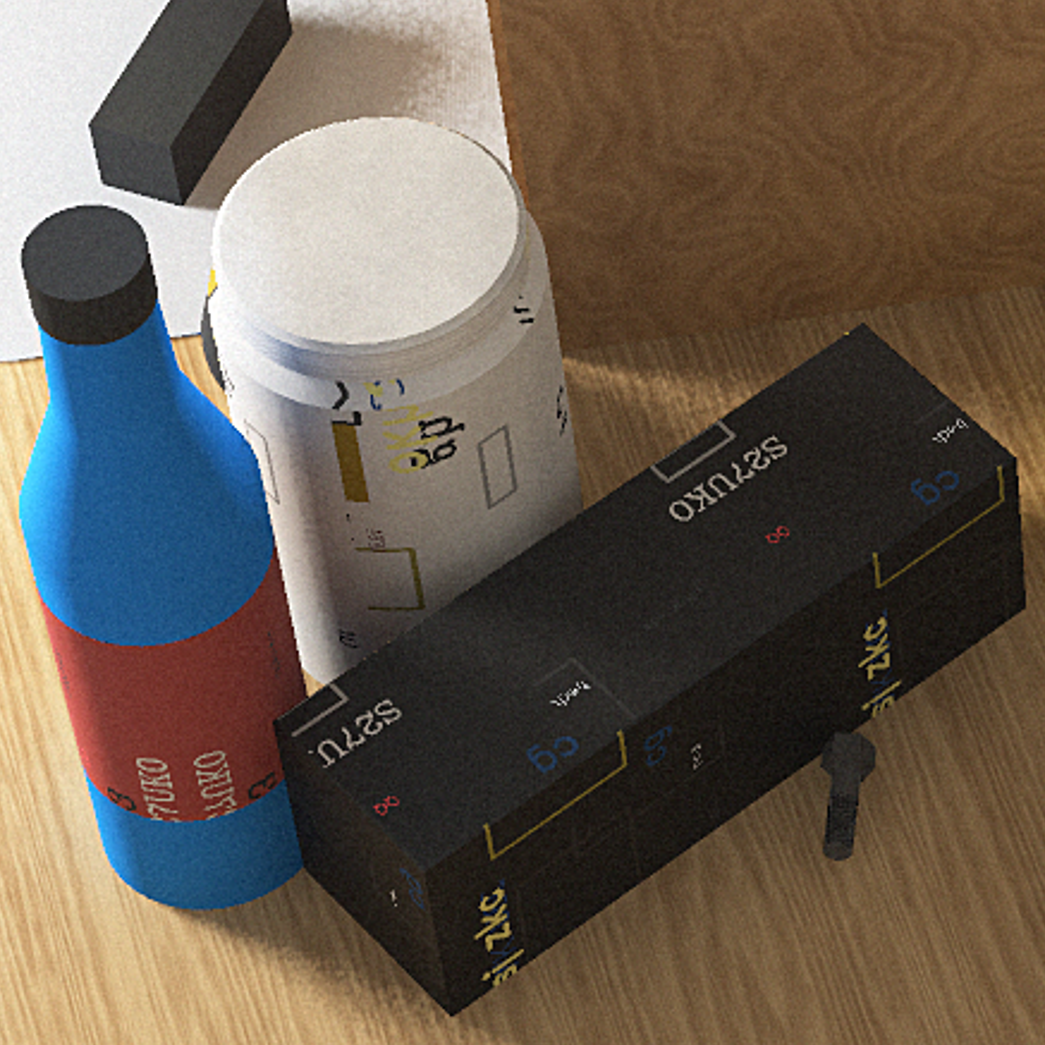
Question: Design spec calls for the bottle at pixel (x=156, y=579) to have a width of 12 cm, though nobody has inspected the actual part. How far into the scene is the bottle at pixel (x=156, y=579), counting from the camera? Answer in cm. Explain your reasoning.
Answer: Actual span ≈ 5.9 cm
Opposite edges: (36, 585), (270, 526)
Span in pixels = √((270 - 36)² + (585 - 526)²) = 241 px
Focal length ≈ 6310 px
Distance from the camera = focal length · actual span / span in pixels = 6310 · 5.9 / 241 = 154.5 cm
